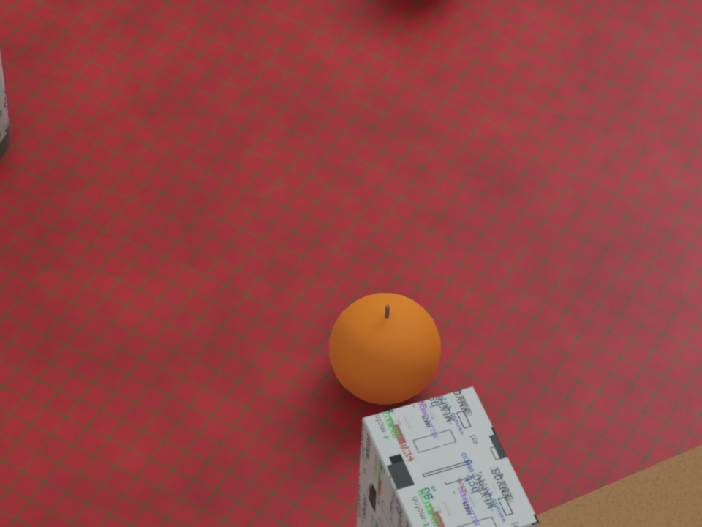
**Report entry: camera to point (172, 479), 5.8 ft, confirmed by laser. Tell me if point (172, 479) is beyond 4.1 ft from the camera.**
Yes.

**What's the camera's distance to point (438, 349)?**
Relative to the camera, point (438, 349) sits at a depth of 5.9 ft.

